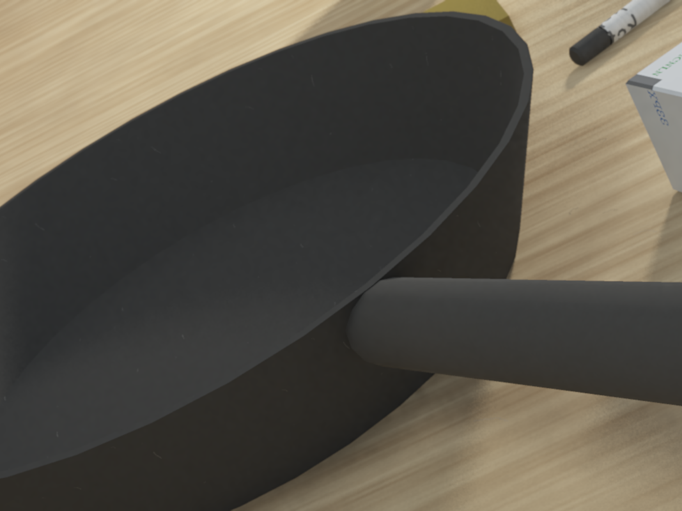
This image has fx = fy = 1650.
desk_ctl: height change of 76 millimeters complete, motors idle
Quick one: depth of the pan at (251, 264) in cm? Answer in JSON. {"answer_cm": 55.2}
